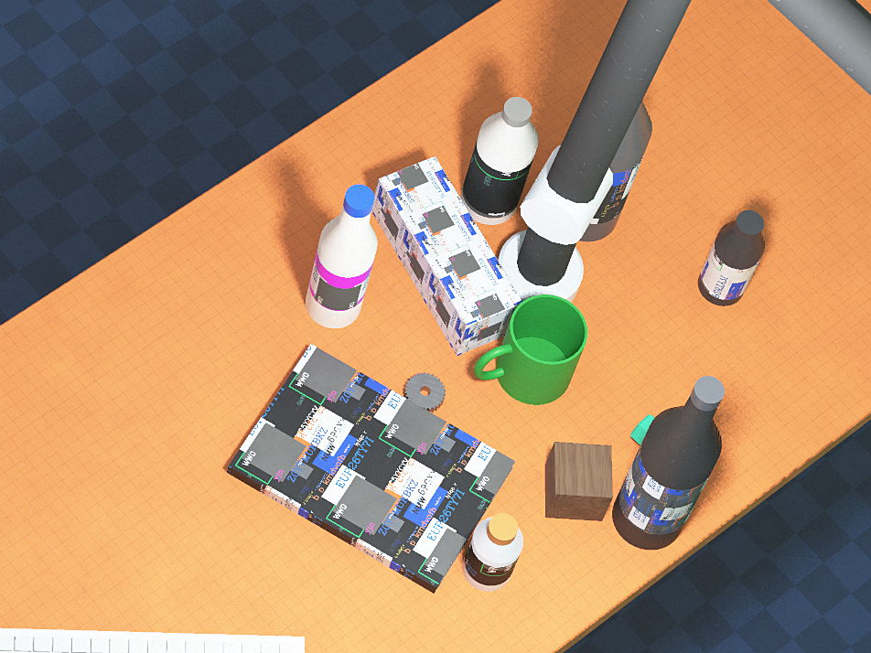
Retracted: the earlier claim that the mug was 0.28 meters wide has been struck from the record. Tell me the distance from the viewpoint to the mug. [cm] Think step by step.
True size ≈ 11.8 cm
Edge pixels: (508, 393), (573, 305)
Size in the image = √((573 - 508)² + (393 - 305)²) = 109 px
Focal length ≈ 3300 px
Depth = focal length · true size / size in the image = 3300 · 11.8 / 109 = 357.2 cm
